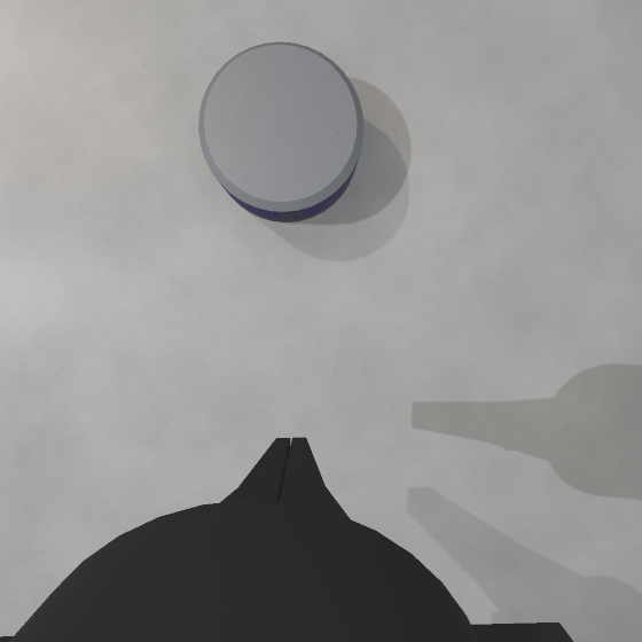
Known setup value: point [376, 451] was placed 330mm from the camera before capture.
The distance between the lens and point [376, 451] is 330mm.
